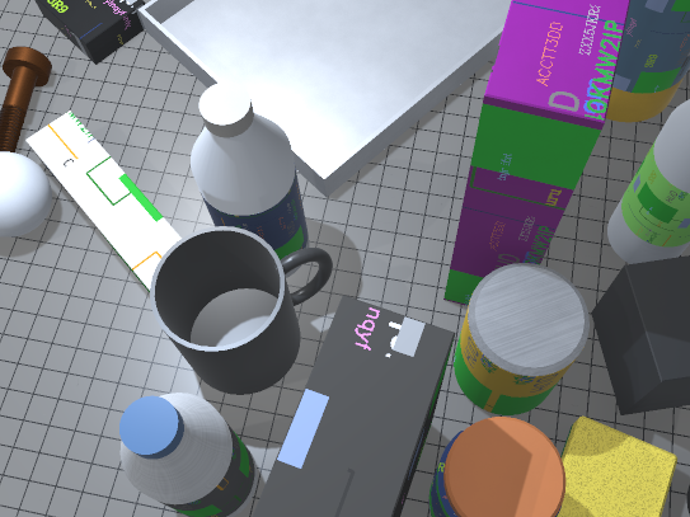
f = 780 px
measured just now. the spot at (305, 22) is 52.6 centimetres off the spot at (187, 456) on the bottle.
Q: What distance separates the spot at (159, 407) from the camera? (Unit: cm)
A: Seen from the camera, the spot at (159, 407) lies at a depth of 47.5 centimetres.
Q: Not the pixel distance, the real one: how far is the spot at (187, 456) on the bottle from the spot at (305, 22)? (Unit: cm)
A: Taking depth into account, the spot at (187, 456) on the bottle and the spot at (305, 22) are 52.6 centimetres apart.
